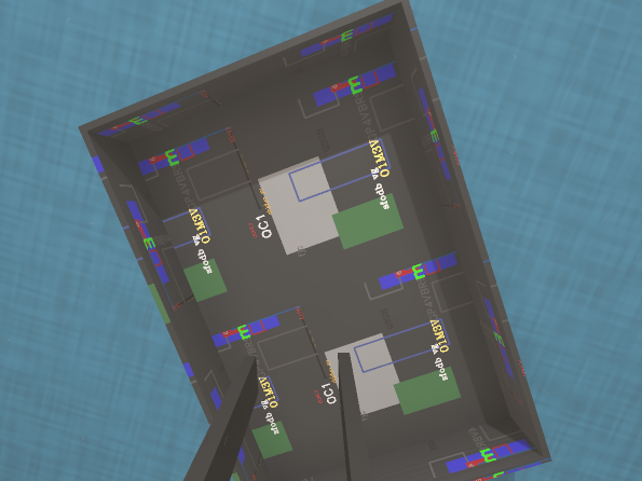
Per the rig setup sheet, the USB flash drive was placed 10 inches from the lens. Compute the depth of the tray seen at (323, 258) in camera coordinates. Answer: 9.2 inches.
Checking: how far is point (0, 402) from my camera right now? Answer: 10.2 inches.
